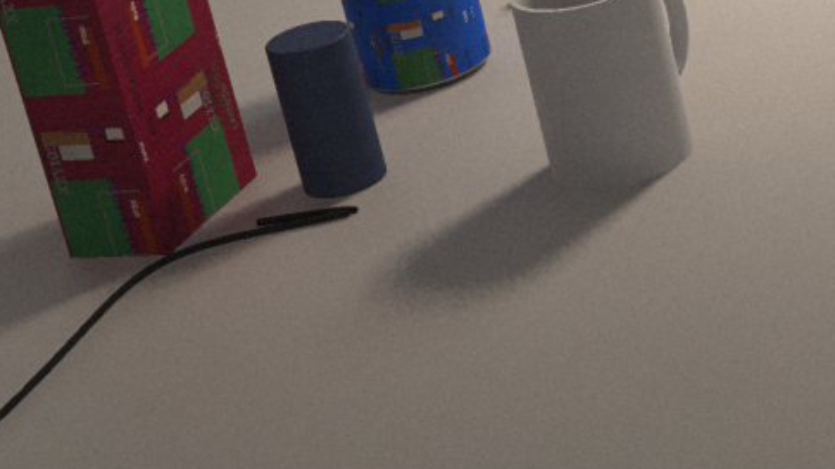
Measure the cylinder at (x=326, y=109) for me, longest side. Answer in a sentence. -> The overall length of the cylinder at (x=326, y=109) works out to 0.09 m.
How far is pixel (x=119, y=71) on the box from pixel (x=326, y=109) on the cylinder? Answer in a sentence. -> Going straight from pixel (x=119, y=71) on the box to pixel (x=326, y=109) on the cylinder covers 0.11 m.
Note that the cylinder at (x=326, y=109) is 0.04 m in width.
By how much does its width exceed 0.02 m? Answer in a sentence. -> That would be 0.02 m.
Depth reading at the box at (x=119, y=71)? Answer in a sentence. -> Along the camera's viewing axis, the box at (x=119, y=71) is 1.5 m out.
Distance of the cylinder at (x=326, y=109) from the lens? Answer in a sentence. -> The distance from the camera to the cylinder at (x=326, y=109) is 1.53 m.
